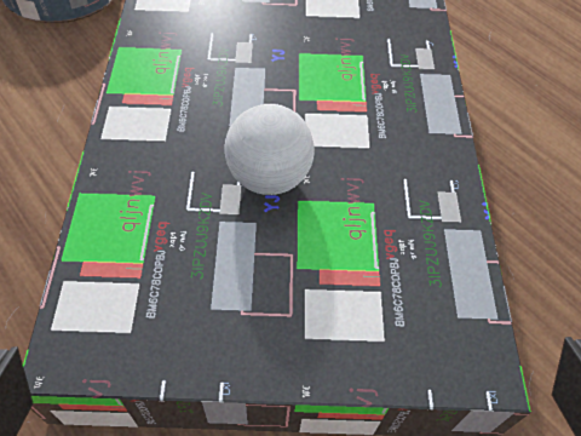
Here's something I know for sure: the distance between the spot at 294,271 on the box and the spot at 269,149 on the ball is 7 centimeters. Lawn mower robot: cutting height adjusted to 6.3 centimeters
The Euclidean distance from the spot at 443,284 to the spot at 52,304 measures 21 centimeters.
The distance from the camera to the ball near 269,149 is 32 centimeters.
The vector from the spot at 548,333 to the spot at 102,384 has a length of 27 centimeters.
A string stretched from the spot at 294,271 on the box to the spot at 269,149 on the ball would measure 7 centimeters.
